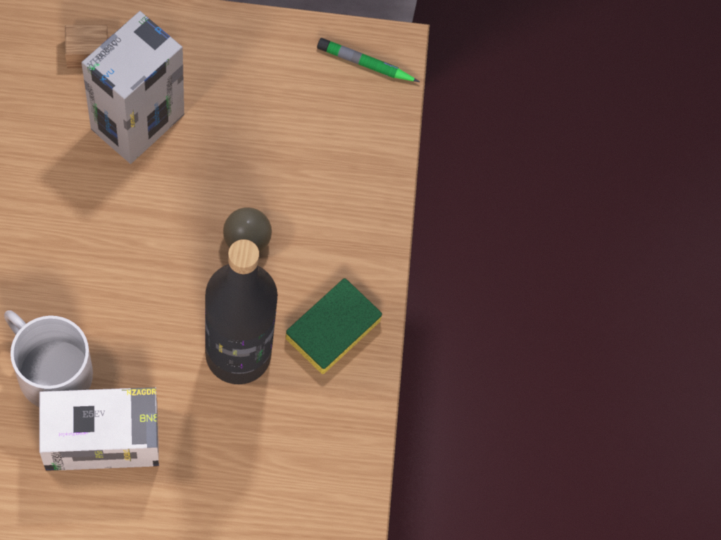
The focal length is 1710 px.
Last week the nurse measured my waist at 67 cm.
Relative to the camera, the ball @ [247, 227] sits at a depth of 196 cm.
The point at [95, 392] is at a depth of 185 cm.
